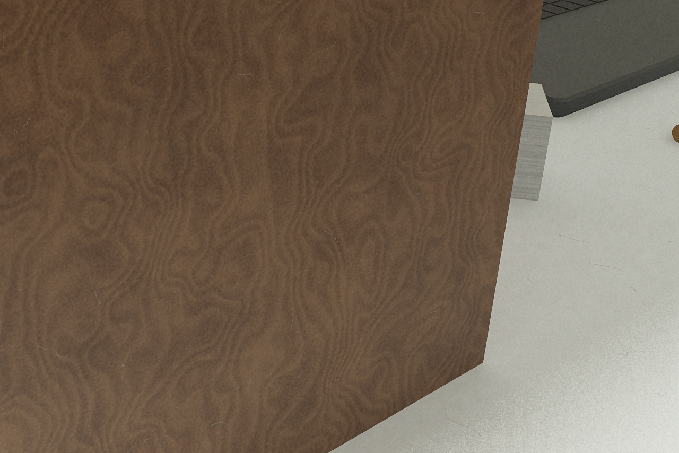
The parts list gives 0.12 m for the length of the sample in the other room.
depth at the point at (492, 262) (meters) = 0.532
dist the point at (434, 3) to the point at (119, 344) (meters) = 0.148
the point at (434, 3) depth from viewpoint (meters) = 0.443
